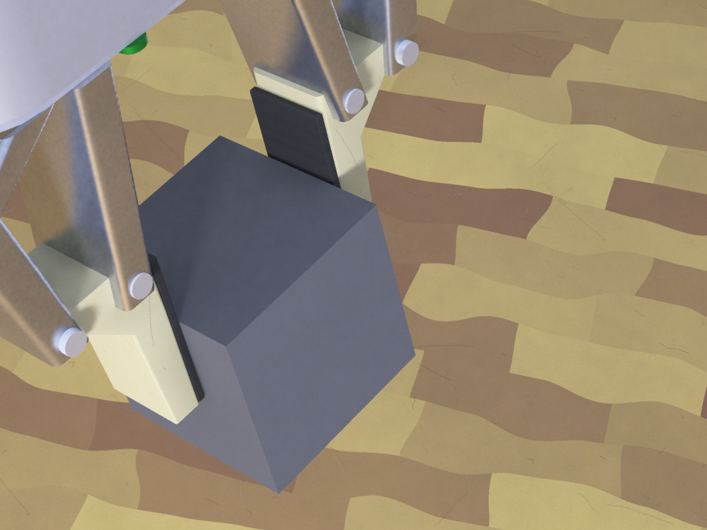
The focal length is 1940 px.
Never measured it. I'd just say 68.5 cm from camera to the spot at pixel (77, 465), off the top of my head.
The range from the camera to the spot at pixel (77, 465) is 73.7 cm.
